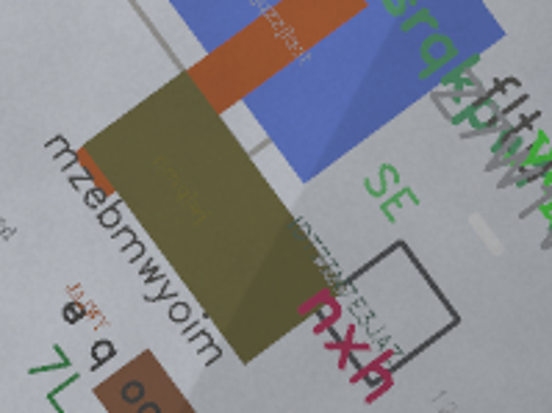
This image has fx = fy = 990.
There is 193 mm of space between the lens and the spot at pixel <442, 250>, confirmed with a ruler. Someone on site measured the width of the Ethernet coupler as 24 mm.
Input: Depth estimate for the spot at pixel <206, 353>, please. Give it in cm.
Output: 19 centimetres.
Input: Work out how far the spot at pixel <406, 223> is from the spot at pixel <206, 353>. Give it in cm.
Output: 4.5 centimetres.
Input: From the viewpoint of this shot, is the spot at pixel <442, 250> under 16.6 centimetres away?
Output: No.
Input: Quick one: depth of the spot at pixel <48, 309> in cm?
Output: 18.6 centimetres.
